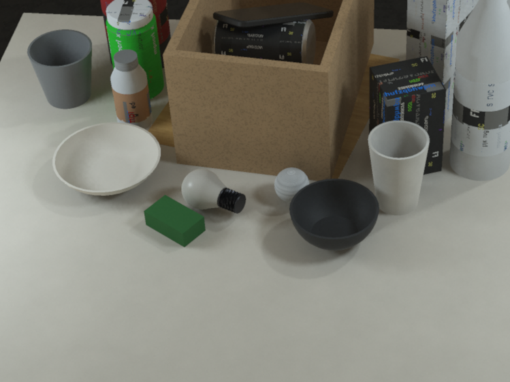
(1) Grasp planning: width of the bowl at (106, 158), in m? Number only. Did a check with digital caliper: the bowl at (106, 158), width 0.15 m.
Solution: 0.15
